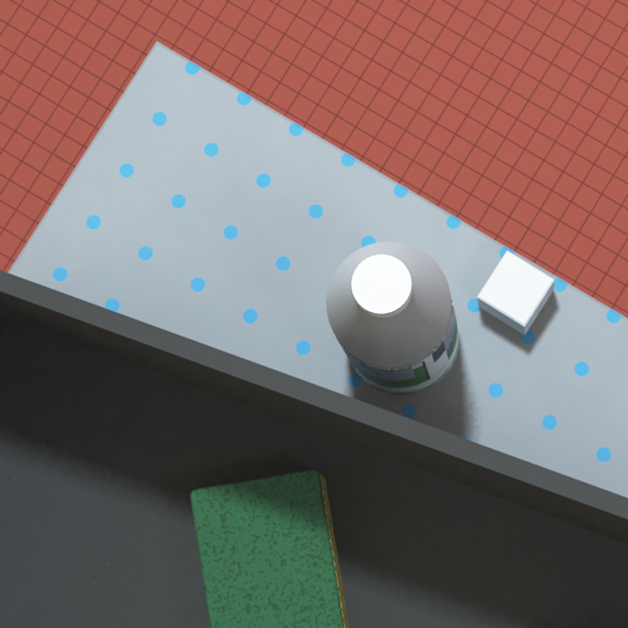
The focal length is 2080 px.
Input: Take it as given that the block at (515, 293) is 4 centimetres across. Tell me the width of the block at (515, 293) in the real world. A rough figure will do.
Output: 4 centimetres
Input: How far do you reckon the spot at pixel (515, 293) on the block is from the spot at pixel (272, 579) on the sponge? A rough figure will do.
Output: Straight line: 24 centimetres.
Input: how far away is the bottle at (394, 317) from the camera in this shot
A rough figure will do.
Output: That's 122 centimetres.
